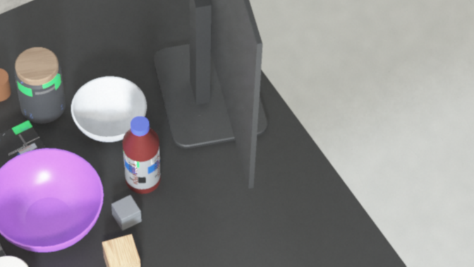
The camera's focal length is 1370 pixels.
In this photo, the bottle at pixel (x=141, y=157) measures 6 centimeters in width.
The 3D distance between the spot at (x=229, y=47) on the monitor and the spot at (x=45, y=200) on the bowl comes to 47 centimeters.
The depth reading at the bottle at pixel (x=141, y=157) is 231 centimeters.
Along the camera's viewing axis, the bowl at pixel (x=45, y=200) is 239 centimeters out.
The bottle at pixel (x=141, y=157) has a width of 6 centimeters.
